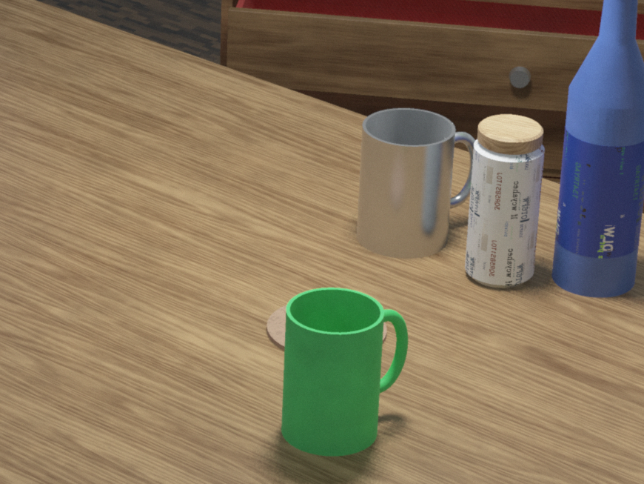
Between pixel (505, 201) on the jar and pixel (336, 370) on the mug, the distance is 0.3 meters.
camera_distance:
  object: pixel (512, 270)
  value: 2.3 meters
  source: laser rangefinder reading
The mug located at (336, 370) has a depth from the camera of 2 meters.
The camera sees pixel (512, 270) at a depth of 2.3 meters.
